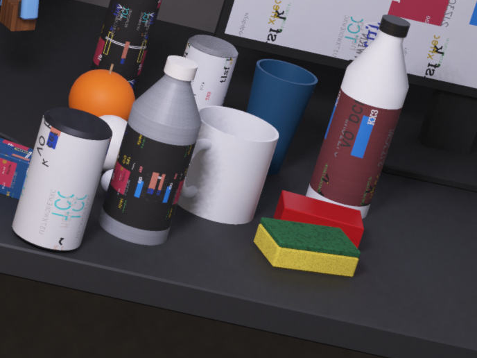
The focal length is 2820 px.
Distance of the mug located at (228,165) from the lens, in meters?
About 2.78m.
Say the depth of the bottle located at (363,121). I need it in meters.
About 2.88m.
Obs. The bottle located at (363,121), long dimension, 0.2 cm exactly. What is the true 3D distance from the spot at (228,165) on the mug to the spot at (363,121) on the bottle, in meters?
About 0.18m.
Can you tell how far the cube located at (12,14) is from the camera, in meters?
About 2.9m.
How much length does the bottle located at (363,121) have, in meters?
That 0.2 cm doesn't fit this picture. I'd estimate 0.2m.
